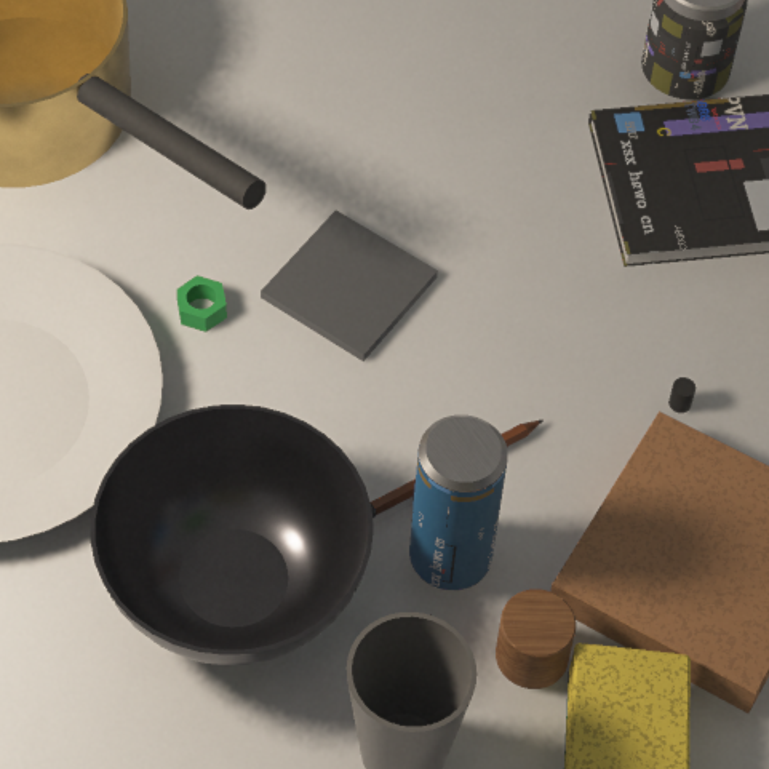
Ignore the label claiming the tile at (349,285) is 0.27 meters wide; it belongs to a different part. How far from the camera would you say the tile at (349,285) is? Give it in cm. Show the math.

Actual size ≈ 8.8 cm
Opposite edges: (298, 252), (402, 317)
Size in the image = √((402 − 298)² + (317 − 252)²) = 123 px
Focal length ≈ 2230 px
Distance from the camera = focal length × actual size ÷ size in the image = 2230 × 8.8 ÷ 123 = 159.5 cm
